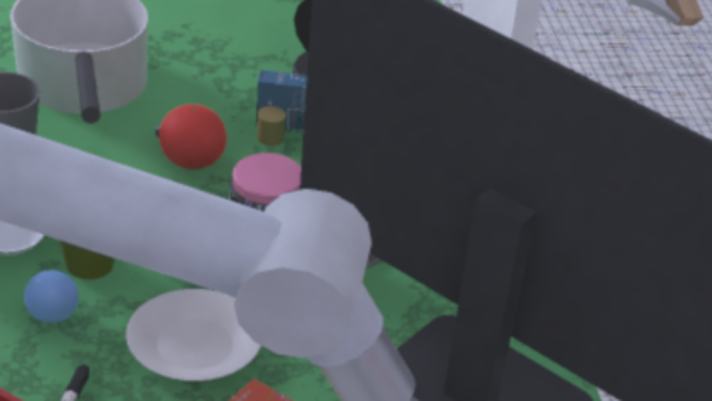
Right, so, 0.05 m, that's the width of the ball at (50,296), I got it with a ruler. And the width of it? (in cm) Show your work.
True size ≈ 5.0 cm (from the question)
There's nothing to calculate: the width is 5.0 cm.
